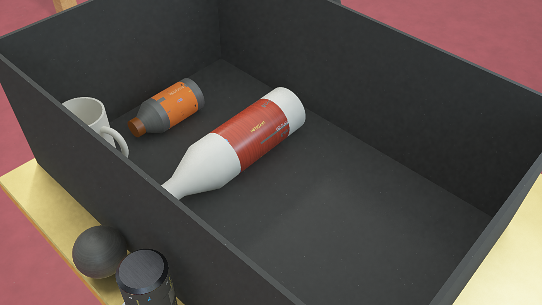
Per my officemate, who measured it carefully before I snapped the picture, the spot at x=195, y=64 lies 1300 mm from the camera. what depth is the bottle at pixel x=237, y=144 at Around 998 mm.
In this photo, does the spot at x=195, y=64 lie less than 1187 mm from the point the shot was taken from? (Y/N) N.
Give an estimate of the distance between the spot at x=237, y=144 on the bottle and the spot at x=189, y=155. Around 99 mm.
